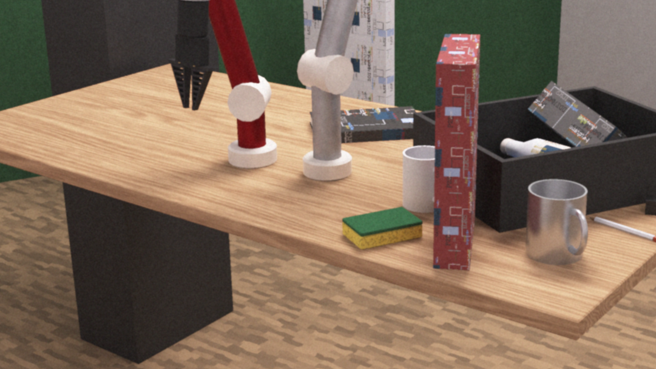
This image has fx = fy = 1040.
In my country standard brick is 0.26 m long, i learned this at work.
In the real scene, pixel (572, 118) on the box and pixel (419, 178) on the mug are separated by 0.32 m, point to point.
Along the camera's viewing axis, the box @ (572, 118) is 1.84 m out.
